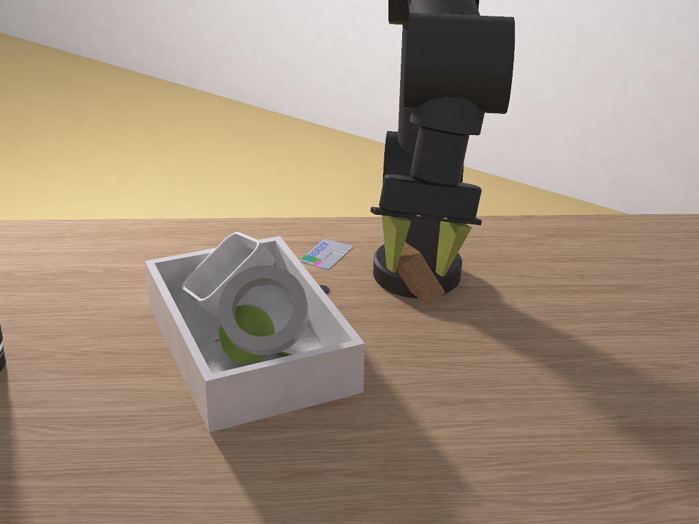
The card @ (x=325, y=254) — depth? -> Roughly 58.1 inches.
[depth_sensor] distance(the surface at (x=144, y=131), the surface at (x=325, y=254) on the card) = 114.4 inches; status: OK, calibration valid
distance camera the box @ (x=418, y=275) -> That's 40.7 inches.
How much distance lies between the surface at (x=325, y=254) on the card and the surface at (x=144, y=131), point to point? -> It comes to 114.4 inches.
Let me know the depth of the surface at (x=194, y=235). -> 60 inches from the camera.
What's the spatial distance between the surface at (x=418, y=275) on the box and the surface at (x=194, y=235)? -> It comes to 23.4 inches.
